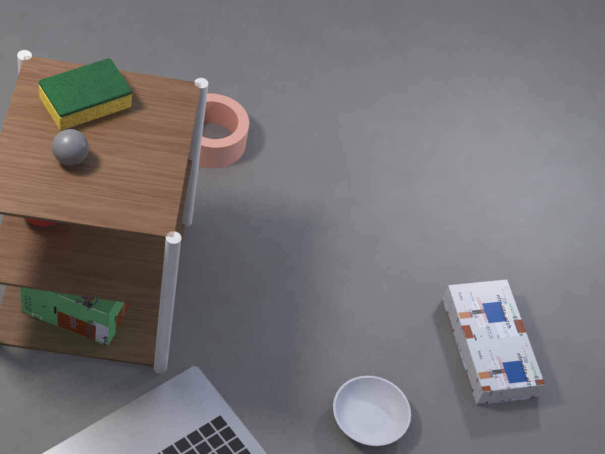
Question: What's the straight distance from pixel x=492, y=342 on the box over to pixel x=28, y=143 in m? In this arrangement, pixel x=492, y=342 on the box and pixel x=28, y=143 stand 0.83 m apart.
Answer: 0.83 m

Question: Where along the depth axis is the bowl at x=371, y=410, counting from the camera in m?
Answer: About 2.05 m

